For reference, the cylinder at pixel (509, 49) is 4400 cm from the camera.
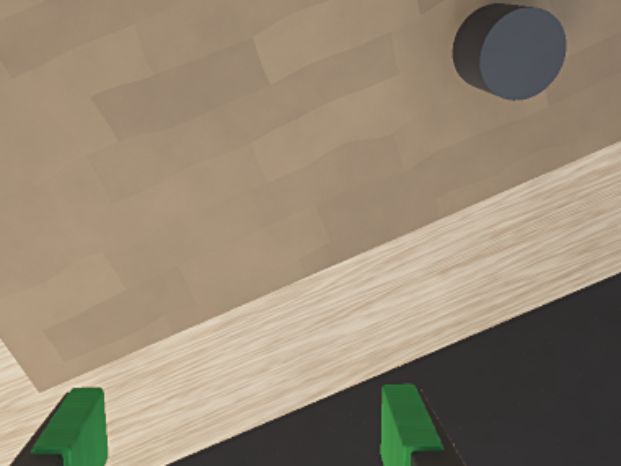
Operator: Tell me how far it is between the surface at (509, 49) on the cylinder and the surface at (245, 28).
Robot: 16.1 cm
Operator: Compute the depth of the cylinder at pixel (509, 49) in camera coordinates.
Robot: 4400 cm can't be right. It looks like about 37.2 cm.
